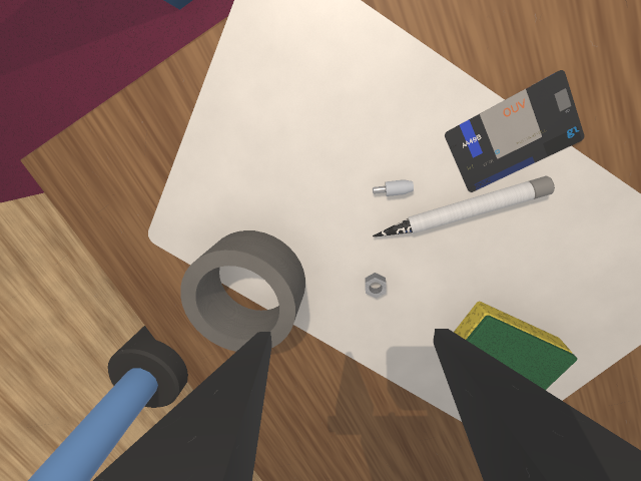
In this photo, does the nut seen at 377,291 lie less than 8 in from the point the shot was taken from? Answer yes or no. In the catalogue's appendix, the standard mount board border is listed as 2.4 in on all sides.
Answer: no
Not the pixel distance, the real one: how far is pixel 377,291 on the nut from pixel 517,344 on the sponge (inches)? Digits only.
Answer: 5
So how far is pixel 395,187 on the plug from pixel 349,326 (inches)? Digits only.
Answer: 6
